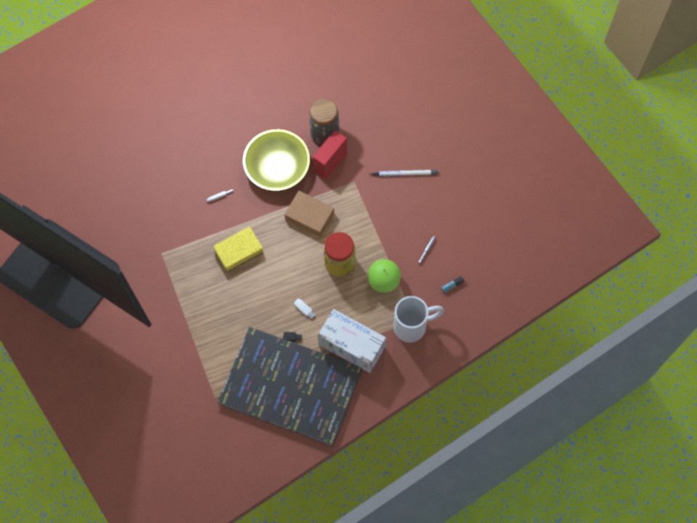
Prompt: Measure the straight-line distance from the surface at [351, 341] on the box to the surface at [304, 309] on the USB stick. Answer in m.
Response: Approximately 0.15 metres.

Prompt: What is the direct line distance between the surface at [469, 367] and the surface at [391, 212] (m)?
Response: Approximately 0.72 metres.

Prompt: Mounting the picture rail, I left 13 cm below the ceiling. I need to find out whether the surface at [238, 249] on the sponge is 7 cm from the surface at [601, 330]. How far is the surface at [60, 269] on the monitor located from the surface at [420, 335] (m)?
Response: Approximately 0.77 metres.

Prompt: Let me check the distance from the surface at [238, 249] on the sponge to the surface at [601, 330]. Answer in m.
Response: Approximately 1.13 metres.

